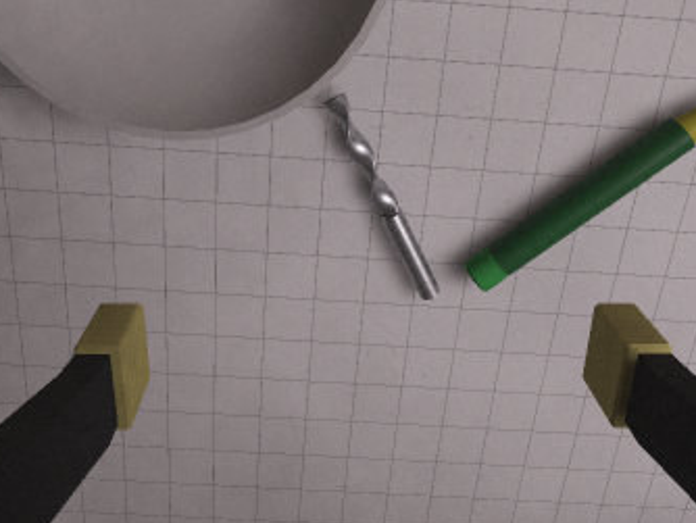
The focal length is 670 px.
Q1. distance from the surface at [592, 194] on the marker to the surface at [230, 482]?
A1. 0.205 metres

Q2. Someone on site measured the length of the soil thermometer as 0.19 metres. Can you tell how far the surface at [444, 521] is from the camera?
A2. 0.334 metres

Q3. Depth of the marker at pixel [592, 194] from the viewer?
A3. 0.244 metres

